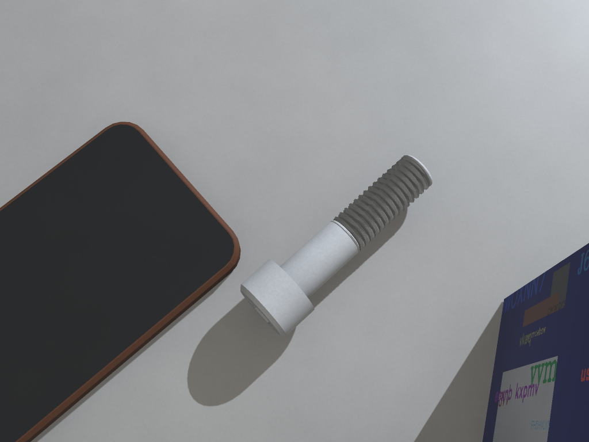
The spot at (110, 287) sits 263 mm from the camera.
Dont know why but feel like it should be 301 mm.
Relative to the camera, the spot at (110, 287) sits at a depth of 263 mm.
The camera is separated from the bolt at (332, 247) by 254 mm.
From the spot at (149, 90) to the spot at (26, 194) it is 65 mm.
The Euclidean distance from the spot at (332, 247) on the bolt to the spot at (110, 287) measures 84 mm.
